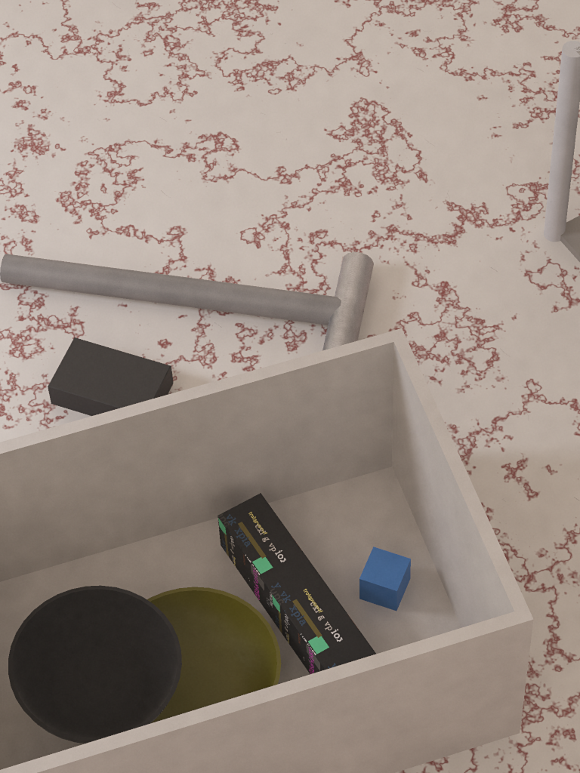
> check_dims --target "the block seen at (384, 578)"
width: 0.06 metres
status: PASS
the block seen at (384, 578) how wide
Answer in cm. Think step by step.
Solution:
Actual span = 6.0 cm (given)
Answer: 6.0 cm
